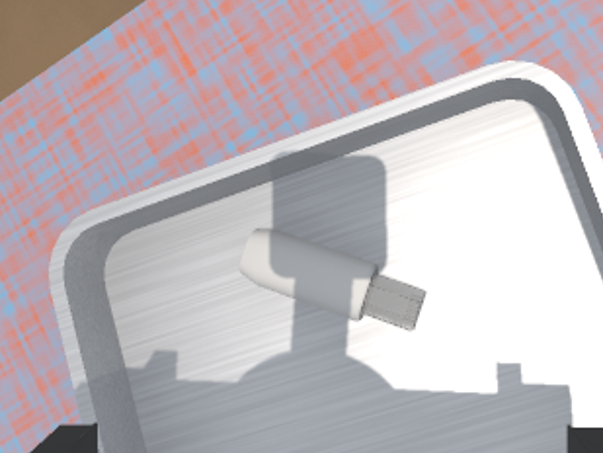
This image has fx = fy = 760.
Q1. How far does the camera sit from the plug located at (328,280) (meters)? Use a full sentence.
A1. In camera coordinates, the plug located at (328,280) has a depth of 0.212 metres.

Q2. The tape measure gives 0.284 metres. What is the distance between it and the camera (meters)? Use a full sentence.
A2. The scene depth at the plug located at (328,280) is 0.284 metres.

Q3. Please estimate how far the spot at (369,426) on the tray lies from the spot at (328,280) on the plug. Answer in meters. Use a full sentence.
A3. From the spot at (369,426) on the tray to the spot at (328,280) on the plug it is 0.059 metres.

